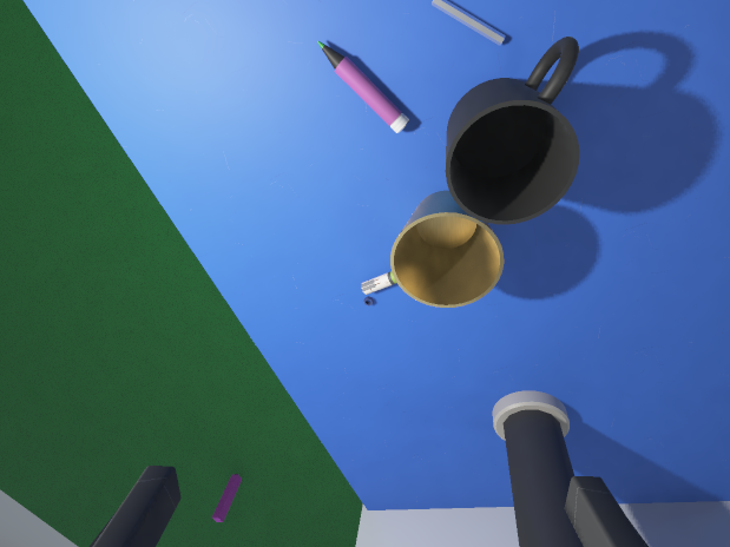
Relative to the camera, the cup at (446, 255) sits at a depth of 40 centimetres.
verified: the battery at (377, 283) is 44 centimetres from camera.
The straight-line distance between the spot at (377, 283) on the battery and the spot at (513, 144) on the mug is 19 centimetres.
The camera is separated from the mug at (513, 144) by 35 centimetres.
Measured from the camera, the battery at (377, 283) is 44 centimetres away.
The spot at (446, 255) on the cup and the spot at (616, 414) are 31 centimetres apart.
